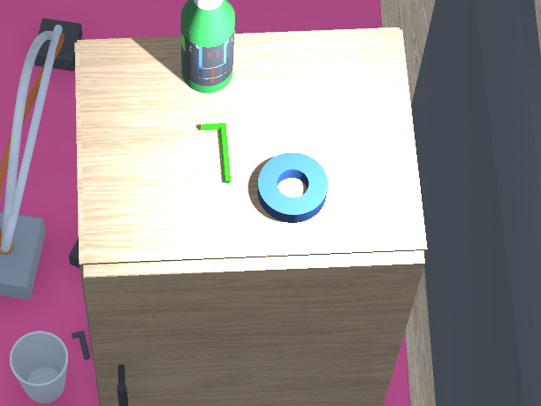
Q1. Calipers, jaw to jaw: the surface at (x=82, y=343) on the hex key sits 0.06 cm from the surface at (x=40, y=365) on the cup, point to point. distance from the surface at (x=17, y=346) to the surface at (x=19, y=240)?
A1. 0.18 m.

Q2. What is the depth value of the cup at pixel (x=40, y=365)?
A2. 2.32 m.

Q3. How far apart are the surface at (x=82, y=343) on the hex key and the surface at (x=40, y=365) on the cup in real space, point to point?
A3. 0.06 cm can't be right. It looks like about 0.06 m.

